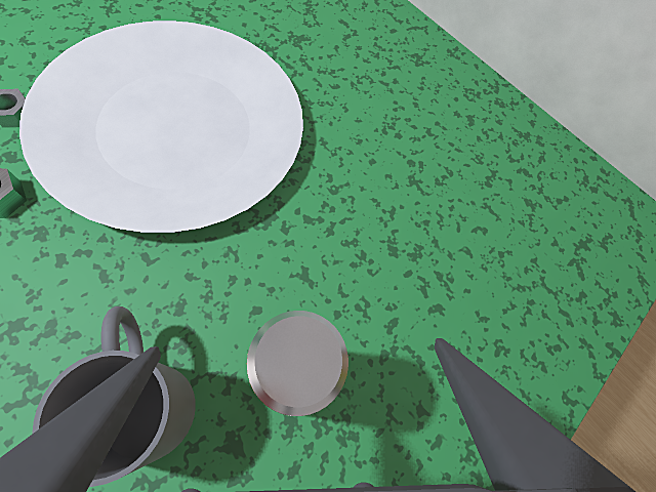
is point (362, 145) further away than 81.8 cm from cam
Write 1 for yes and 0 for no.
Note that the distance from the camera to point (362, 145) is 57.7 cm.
0

